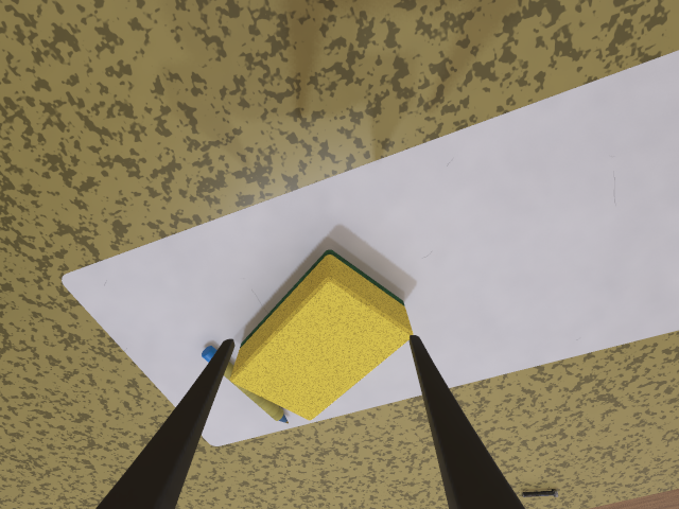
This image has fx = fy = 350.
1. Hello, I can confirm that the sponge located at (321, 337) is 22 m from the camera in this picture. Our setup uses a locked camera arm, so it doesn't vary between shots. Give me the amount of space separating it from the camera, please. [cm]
I think there's been a mix-up: it looks like 22.5 cm, not 22 m.
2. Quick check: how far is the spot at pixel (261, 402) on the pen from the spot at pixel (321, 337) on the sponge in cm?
11.4 cm
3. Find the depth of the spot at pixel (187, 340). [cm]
27.3 cm
